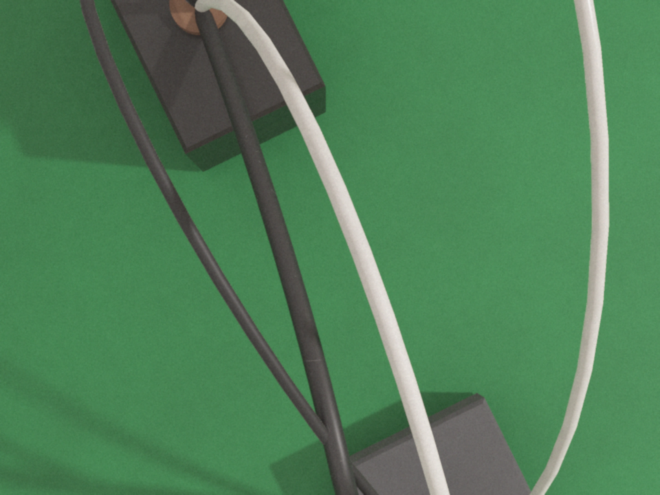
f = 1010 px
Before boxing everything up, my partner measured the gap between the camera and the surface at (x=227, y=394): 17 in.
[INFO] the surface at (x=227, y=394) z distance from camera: 17 in
